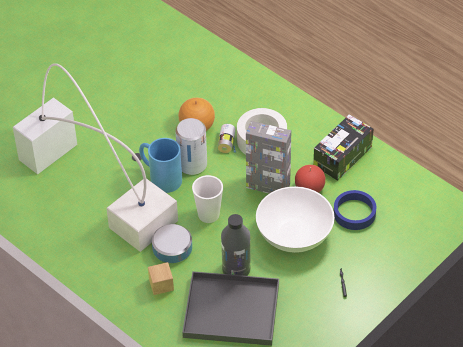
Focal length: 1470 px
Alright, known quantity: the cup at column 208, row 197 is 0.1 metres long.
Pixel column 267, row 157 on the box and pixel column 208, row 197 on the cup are 0.16 metres apart.
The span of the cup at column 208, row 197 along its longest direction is 0.1 metres.
